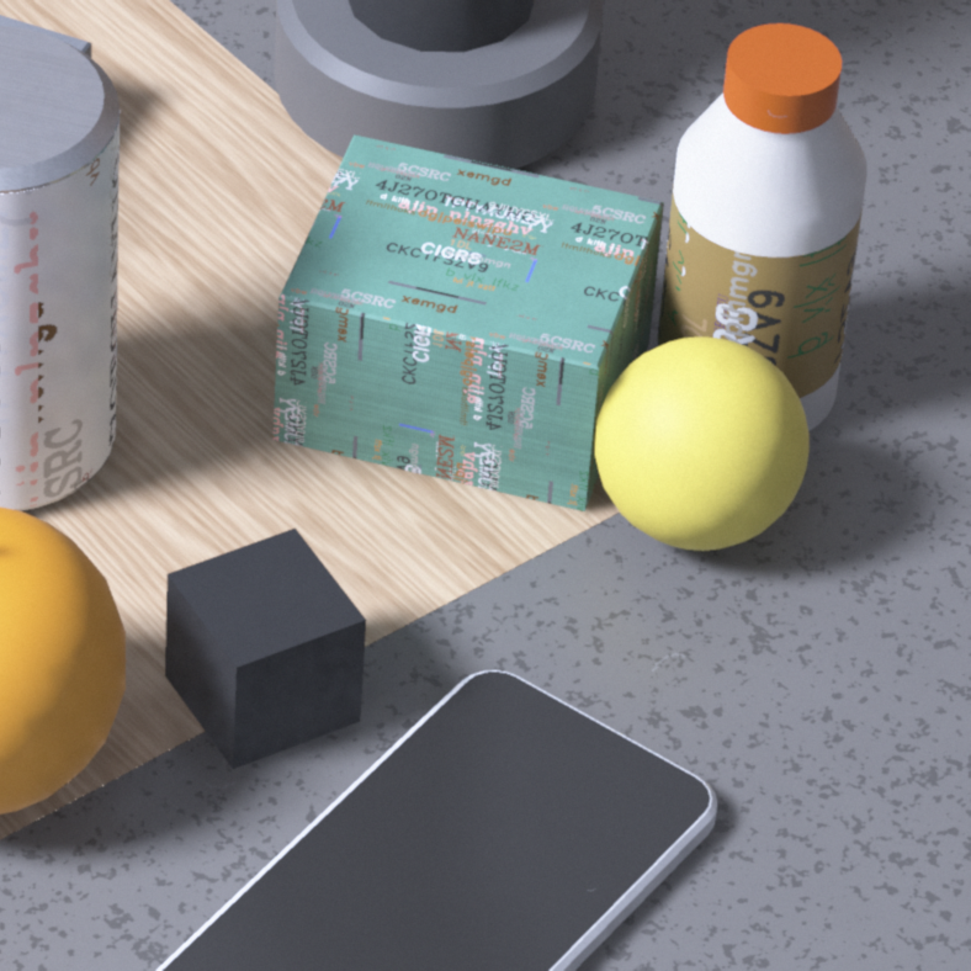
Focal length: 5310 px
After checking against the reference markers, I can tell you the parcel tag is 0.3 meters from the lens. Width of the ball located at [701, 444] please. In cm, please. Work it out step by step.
Distance from the camera: about 140.4 cm
Edges: (599, 471), (804, 415)
Span in pixels = sqrt((804 - 599)^2 + (471 - 415)^2) = 213 px
Real span = distance from the camera * span in pixels / focal length = 140.4 * 213 / 5310 = 5.6 cm
